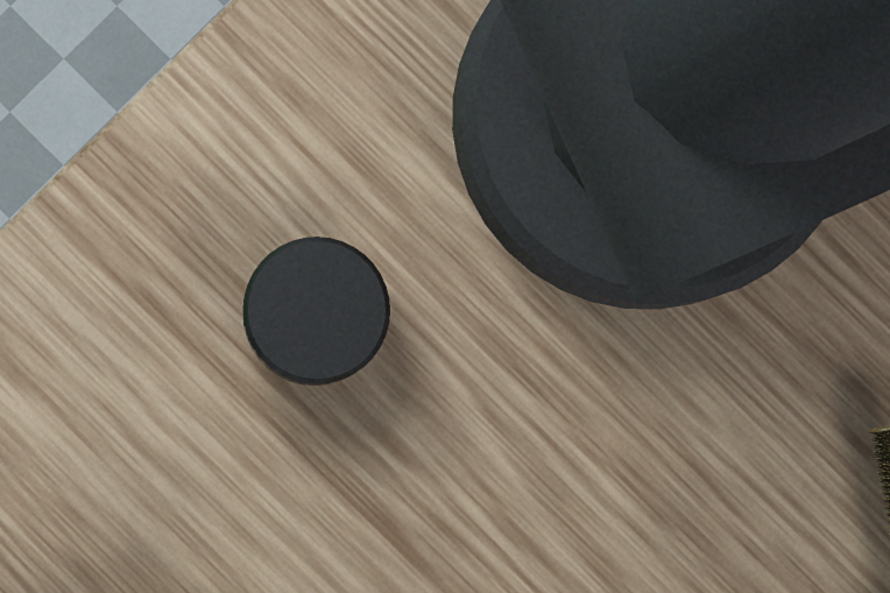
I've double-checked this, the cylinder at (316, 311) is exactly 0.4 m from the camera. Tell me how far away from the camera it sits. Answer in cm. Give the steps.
Depth = 40.0 cm (as stated)
Answer: 40.0 cm
